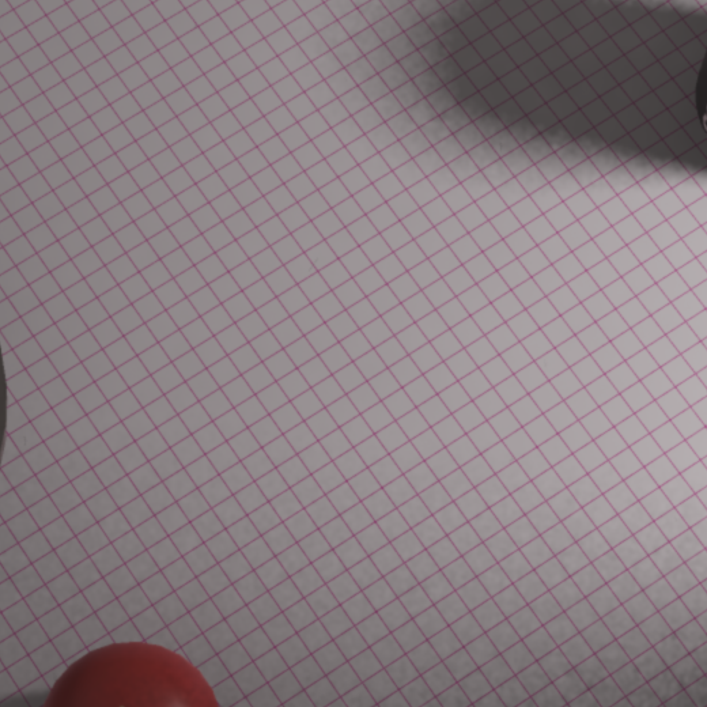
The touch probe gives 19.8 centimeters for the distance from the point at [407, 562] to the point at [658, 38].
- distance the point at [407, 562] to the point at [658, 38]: 19.8 centimeters
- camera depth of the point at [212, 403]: 71.6 centimeters
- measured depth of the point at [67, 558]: 69.7 centimeters
